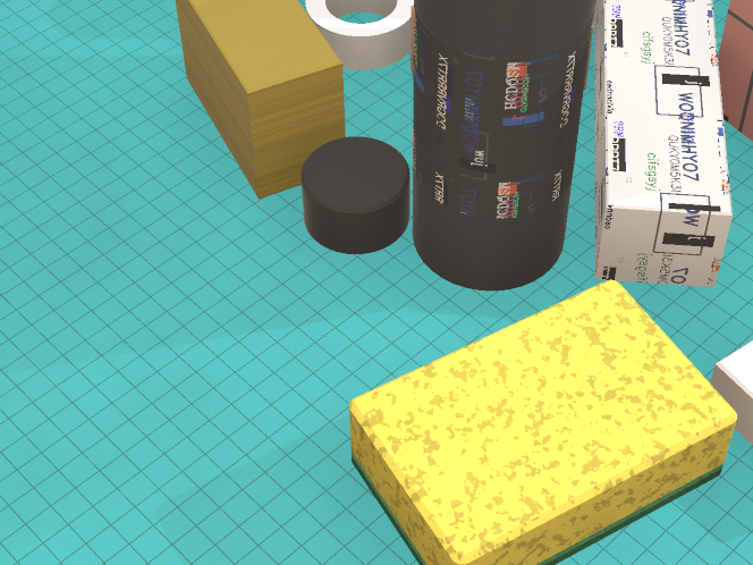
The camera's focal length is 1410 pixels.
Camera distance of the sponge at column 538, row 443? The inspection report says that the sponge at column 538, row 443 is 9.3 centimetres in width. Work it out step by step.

True size = 9.3 cm, as given
Edges: (489, 335), (599, 540)
Apparent size = sqrt((599 - 489)^2 + (540 - 335)^2) = 233 px
Distance = focal length * true size / apparent size = 1410 * 9.3 / 233 = 56.3 cm
